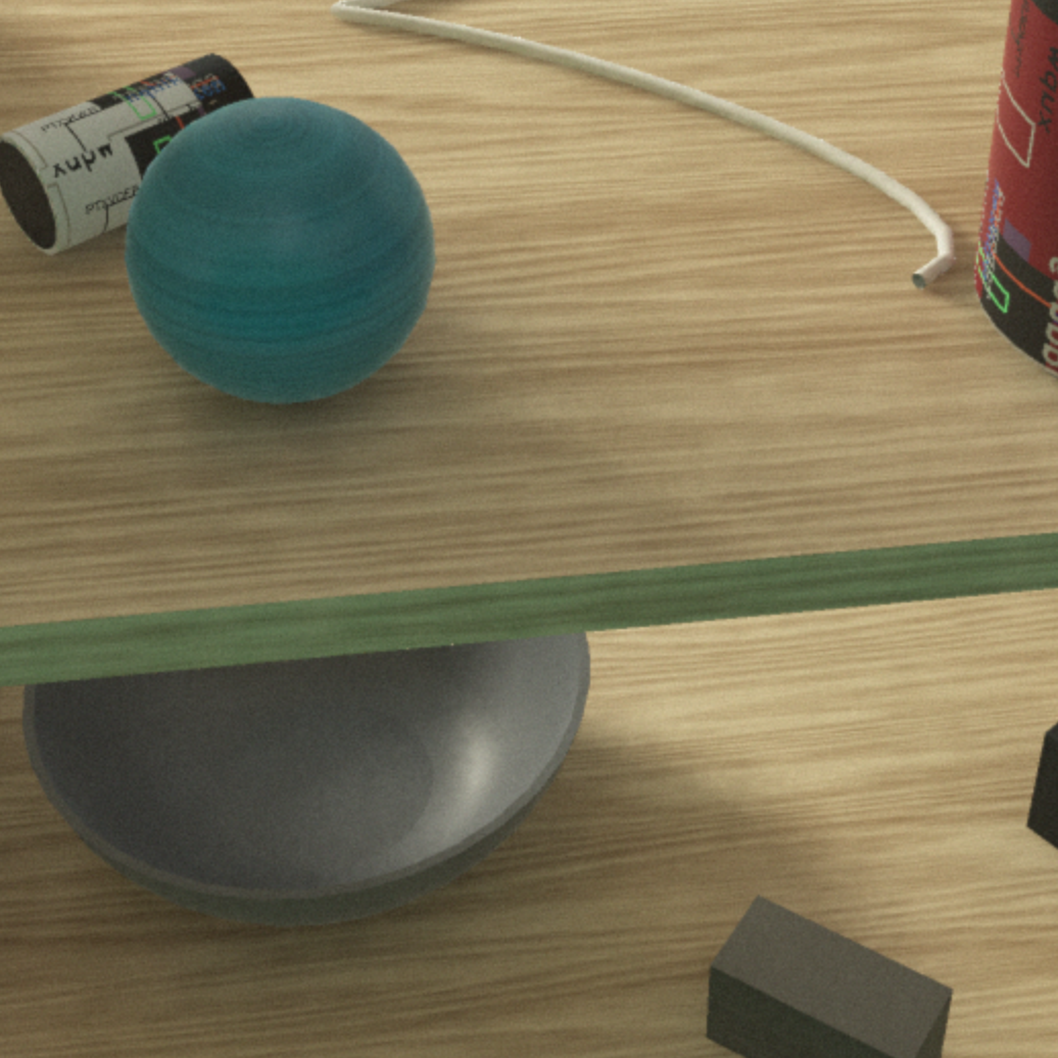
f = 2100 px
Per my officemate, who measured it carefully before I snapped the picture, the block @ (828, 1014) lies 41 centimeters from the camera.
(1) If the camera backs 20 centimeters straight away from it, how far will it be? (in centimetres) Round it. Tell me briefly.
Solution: That would be 61 centimeters.
